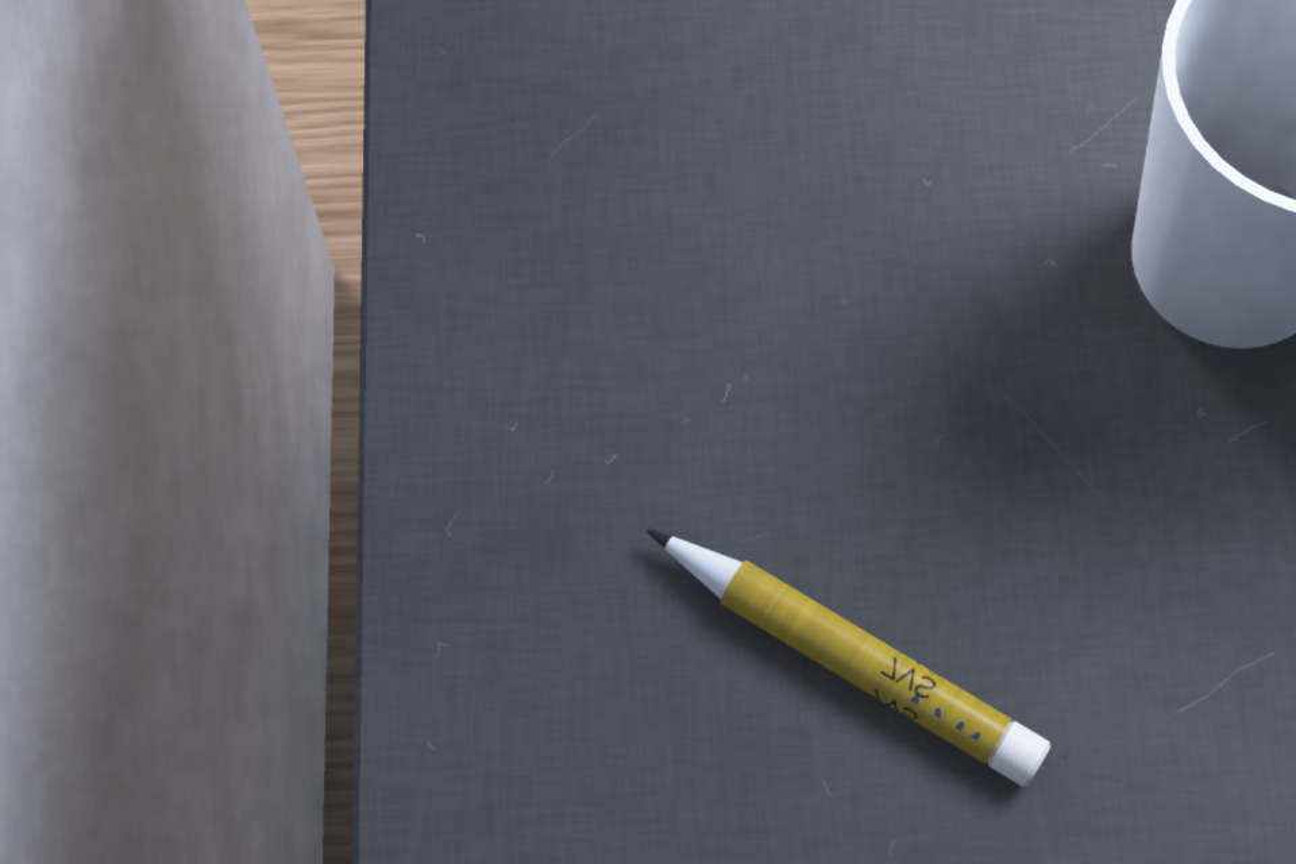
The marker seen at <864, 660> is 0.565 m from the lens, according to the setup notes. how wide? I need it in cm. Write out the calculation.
Distance from the camera ≈ 56.5 cm (given)
Endpoints: (830, 669), (856, 626)
Size in the image = √((856 - 830)² + (669 - 626)²) = 50 px
Focal length ≈ 2160 px
Actual size = distance from the camera × size in the image / focal length = 56.5 × 50 / 2160 = 1.3 cm
